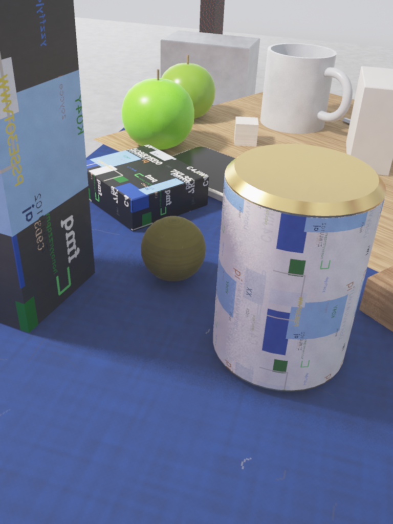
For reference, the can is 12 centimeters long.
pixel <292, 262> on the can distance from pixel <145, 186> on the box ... 20 centimeters.
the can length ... 12 centimeters.
